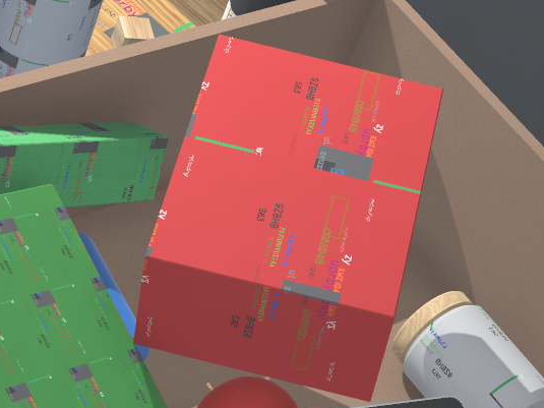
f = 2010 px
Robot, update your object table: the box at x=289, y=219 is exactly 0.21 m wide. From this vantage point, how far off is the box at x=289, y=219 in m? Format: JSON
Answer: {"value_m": 1.7}
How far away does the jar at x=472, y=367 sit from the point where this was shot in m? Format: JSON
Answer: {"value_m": 1.93}
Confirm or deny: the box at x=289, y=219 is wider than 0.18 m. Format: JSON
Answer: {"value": true}
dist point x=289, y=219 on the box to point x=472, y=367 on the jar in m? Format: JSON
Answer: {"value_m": 0.32}
